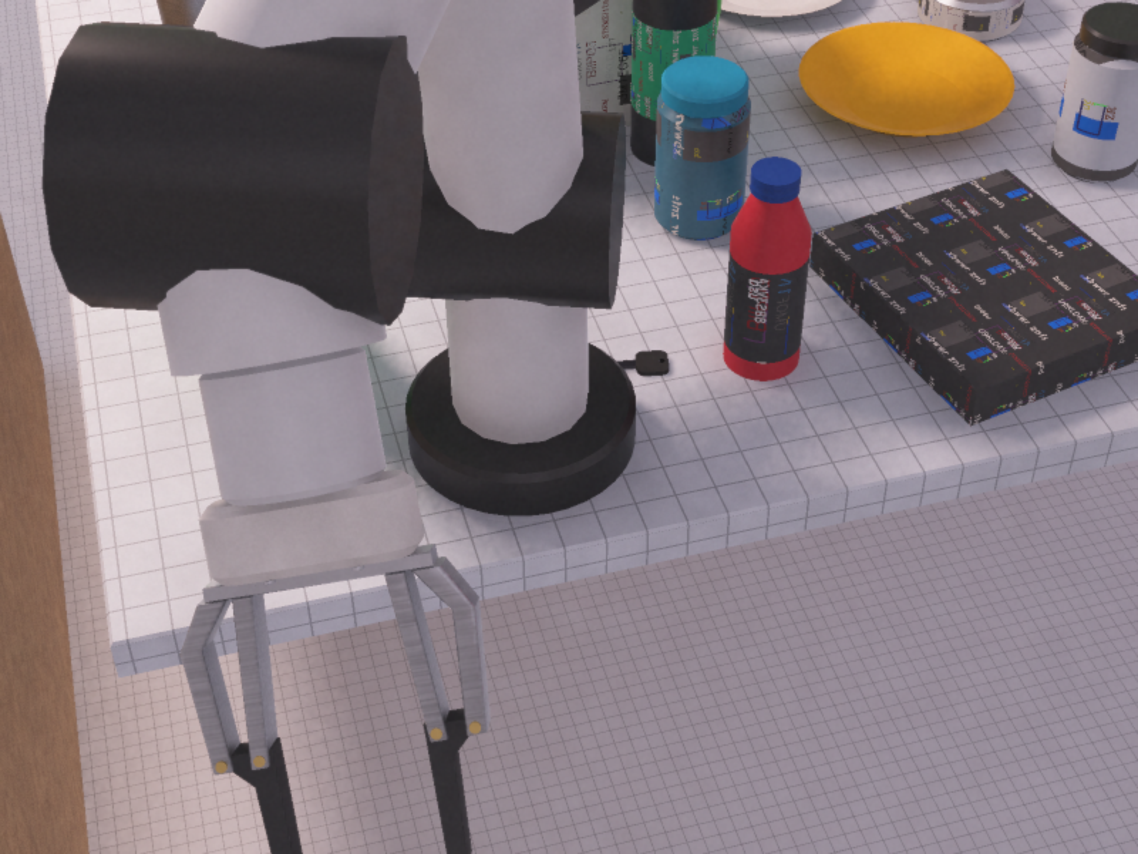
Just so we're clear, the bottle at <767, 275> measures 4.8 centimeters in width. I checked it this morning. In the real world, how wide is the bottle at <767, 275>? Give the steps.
Real size = 4.8 cm (as stated)
Answer: 4.8 cm
